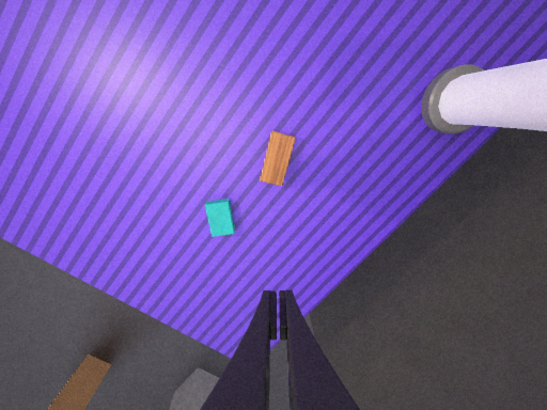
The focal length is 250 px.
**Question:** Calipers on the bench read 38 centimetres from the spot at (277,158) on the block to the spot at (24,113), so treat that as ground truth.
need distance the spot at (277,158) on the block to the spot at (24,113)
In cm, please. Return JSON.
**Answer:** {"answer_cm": 38}

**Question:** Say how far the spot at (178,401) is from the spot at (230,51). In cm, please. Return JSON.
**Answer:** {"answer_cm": 220.8}

